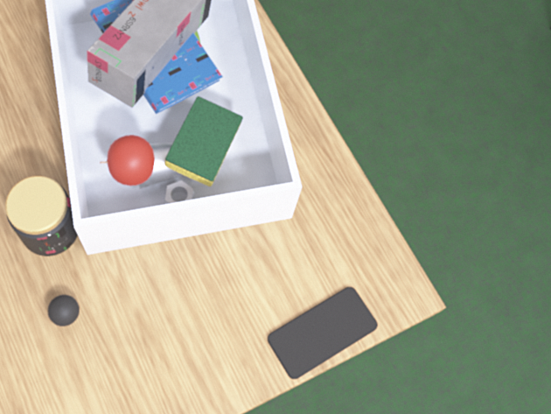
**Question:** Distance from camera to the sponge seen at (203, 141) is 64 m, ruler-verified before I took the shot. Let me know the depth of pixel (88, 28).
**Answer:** 1.179 m

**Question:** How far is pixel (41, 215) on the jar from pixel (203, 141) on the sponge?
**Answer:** 0.245 m

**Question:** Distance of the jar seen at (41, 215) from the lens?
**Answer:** 0.954 m

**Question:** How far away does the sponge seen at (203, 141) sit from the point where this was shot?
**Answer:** That 64 m doesn't fit this picture. I'd estimate 1.041 m.

